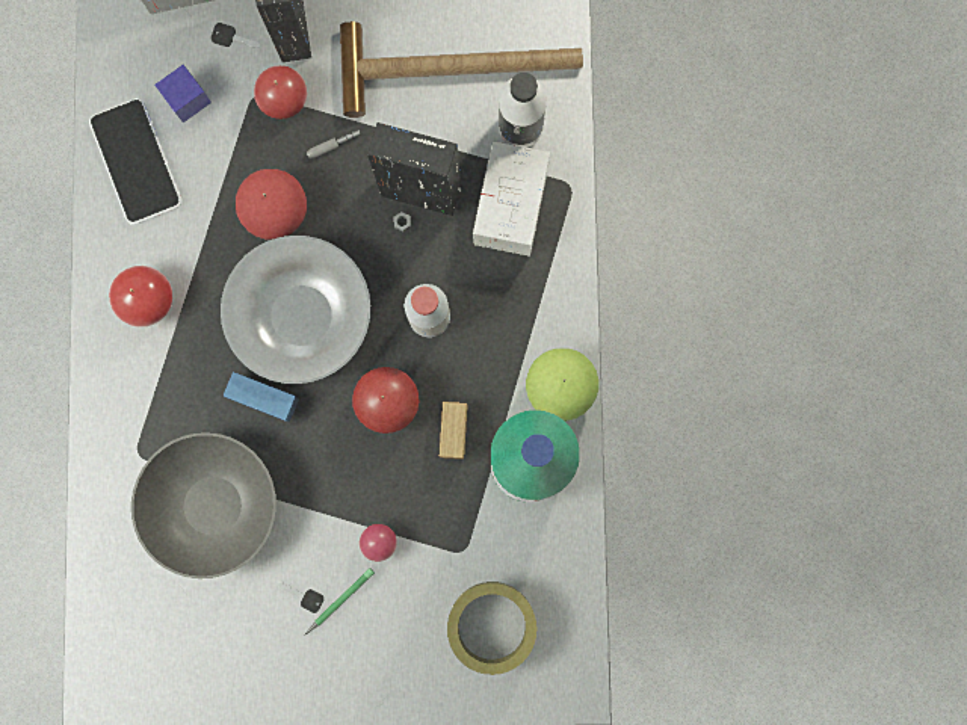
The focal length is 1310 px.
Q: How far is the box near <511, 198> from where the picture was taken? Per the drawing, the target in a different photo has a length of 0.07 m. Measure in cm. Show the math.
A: Actual span ≈ 12.1 cm
Endpoints: (500, 250), (521, 146)
Span in the image = √((521 − 500)² + (250 − 146)²) = 106 px
Distance from the camera = focal length × actual span ÷ span in the image = 1310 × 12.1 ÷ 106 = 149.5 cm
